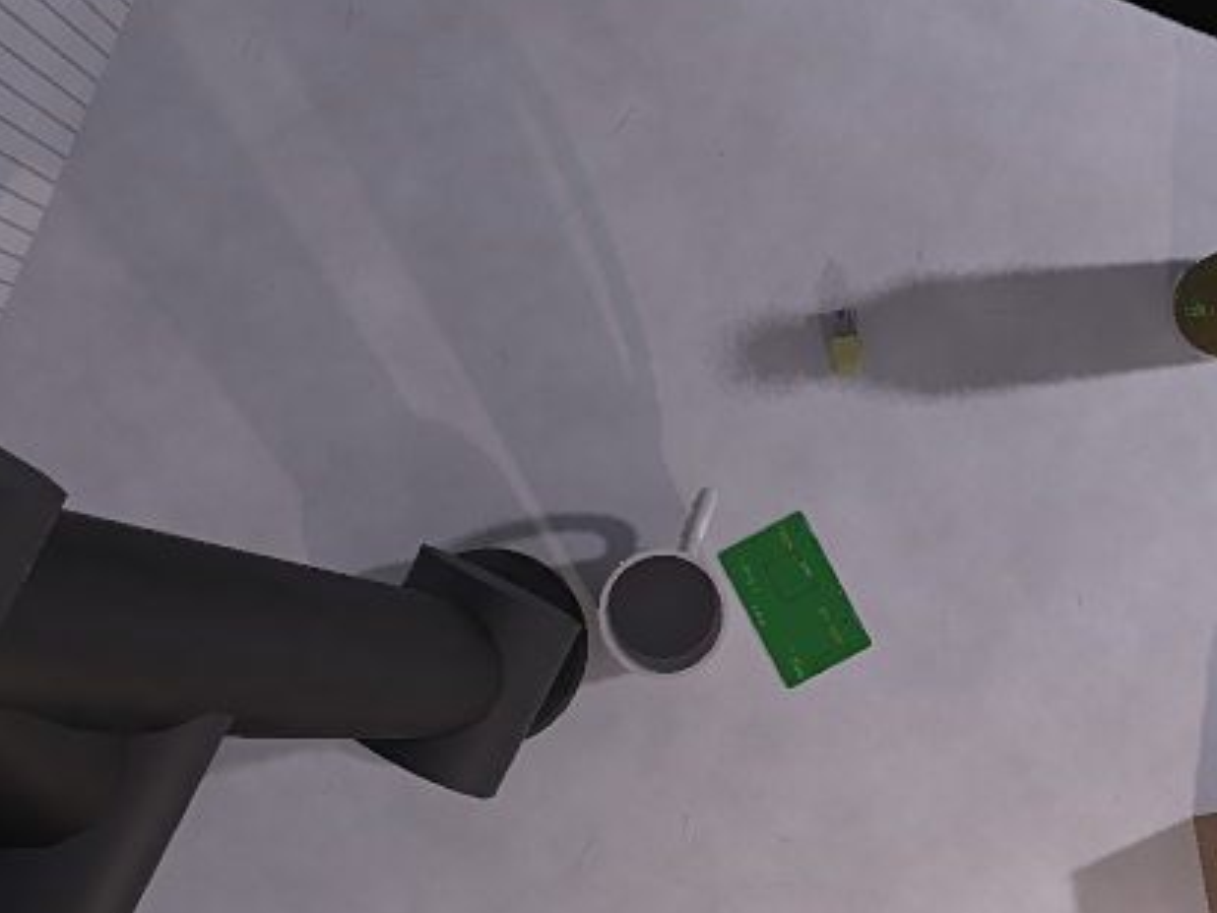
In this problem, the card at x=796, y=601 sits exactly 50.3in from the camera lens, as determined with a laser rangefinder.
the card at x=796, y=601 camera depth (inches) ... 50.3
